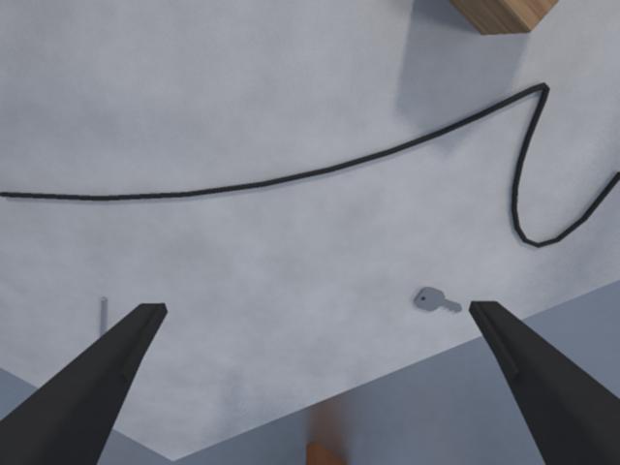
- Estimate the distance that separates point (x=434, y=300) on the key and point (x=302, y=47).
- 0.198 m.
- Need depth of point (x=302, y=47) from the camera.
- 0.167 m.
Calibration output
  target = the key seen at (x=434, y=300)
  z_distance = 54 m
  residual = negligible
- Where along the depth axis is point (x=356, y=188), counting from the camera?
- 0.206 m.
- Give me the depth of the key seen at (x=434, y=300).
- I think there's been a mix-up: it looks like 0.249 m, not 54 m.
